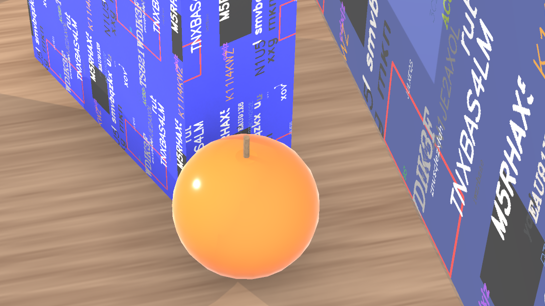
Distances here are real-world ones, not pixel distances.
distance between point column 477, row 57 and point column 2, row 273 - 0.242 meters
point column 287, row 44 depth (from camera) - 0.53 meters
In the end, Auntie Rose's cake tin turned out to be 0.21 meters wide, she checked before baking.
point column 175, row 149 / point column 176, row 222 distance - 0.039 meters
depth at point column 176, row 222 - 0.513 meters
